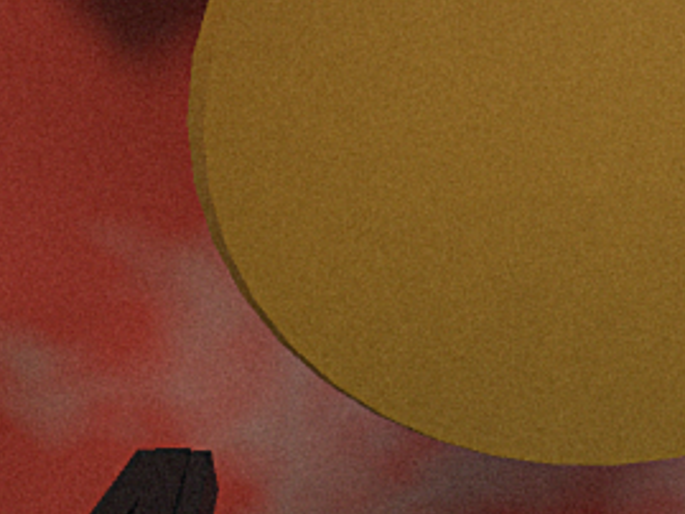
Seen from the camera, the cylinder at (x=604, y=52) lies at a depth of 7 centimeters.
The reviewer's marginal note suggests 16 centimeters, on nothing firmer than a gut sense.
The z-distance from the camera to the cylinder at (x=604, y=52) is 7 centimeters.
